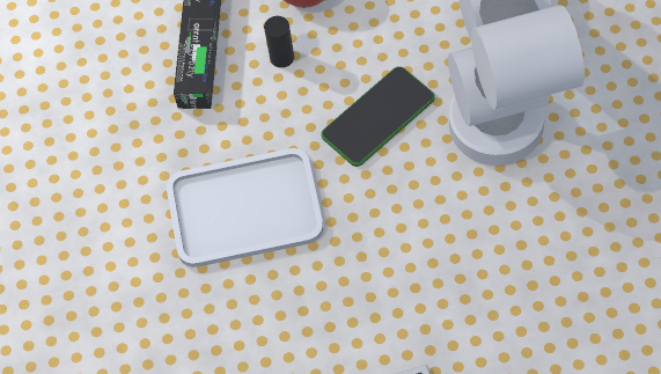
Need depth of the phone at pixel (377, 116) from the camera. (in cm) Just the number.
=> 210
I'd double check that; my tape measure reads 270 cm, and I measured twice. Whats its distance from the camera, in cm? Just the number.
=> 270
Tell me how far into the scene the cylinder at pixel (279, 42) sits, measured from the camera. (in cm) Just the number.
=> 270
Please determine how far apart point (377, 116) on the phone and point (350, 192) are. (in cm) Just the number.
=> 14
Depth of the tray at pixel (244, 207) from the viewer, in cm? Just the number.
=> 265
